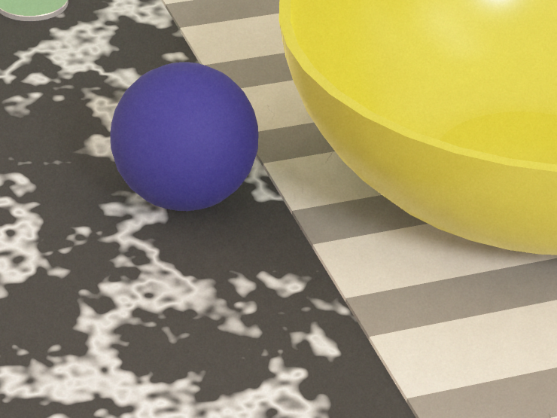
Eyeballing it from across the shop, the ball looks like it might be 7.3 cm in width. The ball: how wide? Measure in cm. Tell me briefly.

It's about 3.9 cm across.

